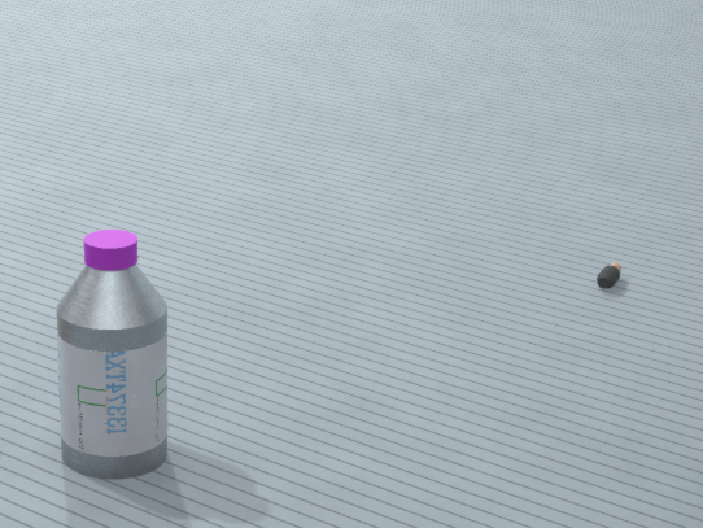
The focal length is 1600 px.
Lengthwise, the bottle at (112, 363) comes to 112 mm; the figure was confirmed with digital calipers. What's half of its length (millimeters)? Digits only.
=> 56
